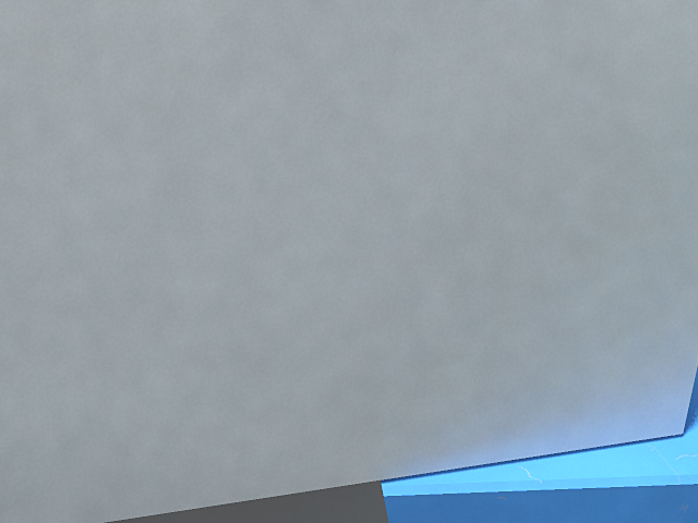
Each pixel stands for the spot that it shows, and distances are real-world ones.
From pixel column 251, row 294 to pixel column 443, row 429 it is 8.1 cm.
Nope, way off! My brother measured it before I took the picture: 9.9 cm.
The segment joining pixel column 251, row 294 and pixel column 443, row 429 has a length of 9.9 cm.
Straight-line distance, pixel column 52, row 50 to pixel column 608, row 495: 26.7 cm.
